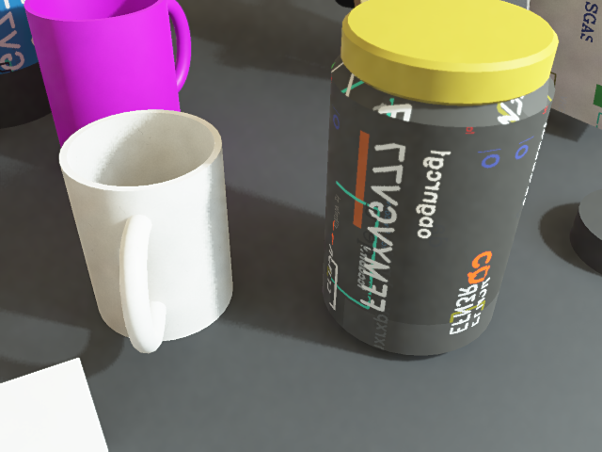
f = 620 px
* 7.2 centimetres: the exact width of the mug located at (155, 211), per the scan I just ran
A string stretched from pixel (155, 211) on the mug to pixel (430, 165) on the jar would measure 12 centimetres.
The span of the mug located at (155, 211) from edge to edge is 7.2 centimetres.
